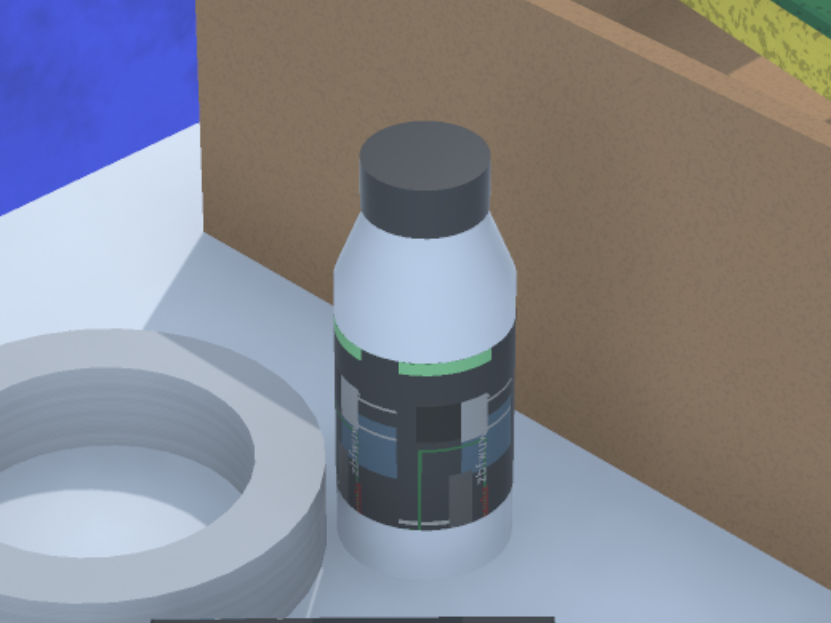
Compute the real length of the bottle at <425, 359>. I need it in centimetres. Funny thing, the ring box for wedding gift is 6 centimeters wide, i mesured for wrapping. roughly 11.2 centimeters
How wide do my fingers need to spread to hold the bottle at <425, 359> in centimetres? roughly 4.2 centimeters
